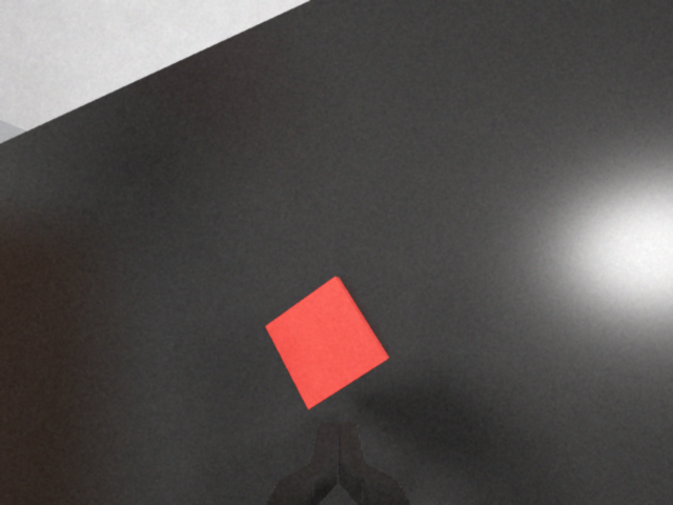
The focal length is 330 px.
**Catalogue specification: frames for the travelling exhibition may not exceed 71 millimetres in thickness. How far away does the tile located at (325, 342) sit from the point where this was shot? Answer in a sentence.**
I'd say 173 millimetres.

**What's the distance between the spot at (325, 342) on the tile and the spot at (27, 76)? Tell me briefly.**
Close to 2007 millimetres.

